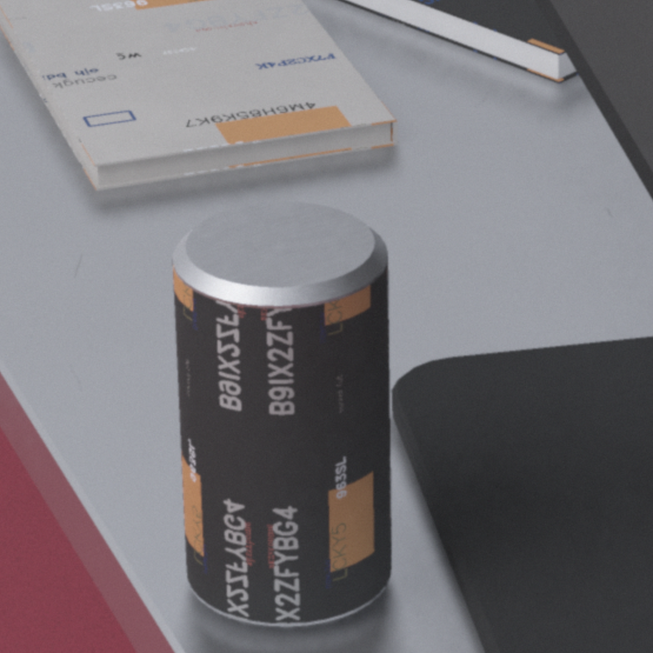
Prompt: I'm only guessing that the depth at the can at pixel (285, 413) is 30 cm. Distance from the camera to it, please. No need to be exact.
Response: 106 cm

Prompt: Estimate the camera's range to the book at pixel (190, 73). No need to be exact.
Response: 145 cm

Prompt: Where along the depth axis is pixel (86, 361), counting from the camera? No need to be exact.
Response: 126 cm

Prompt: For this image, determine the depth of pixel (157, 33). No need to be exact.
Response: 149 cm

